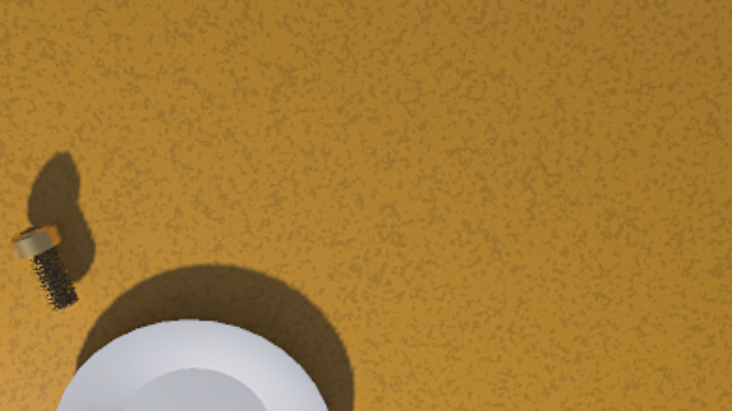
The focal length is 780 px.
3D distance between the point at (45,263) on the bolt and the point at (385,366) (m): 0.2
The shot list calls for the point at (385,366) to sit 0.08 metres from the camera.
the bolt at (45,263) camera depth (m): 0.4
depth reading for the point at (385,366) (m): 0.45
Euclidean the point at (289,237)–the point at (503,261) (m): 0.12
